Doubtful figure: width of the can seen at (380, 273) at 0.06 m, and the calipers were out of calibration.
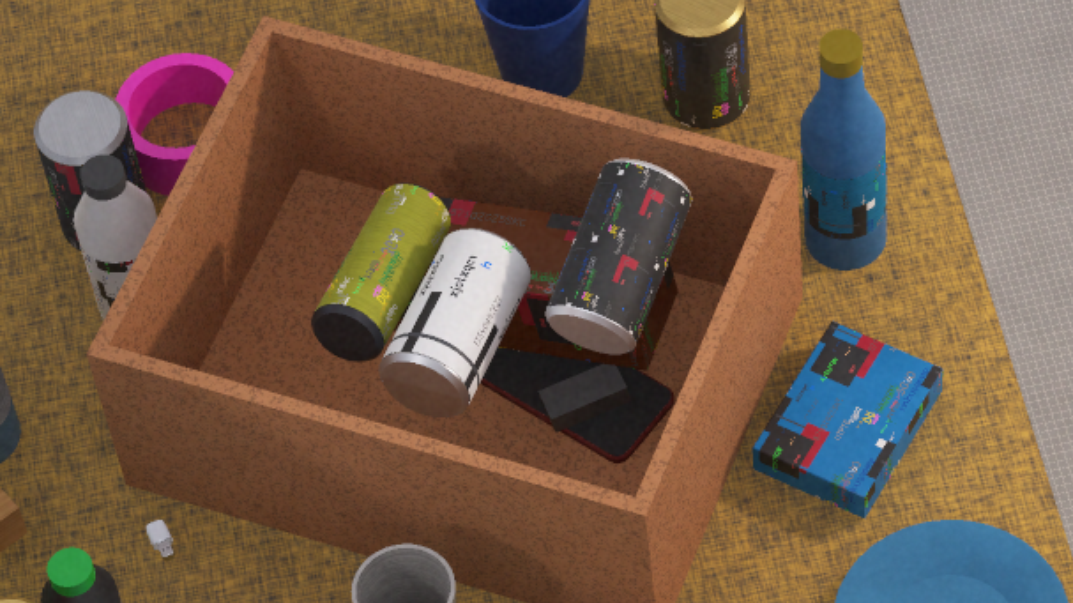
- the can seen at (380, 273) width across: 0.05 m
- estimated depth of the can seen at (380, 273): 2.88 m
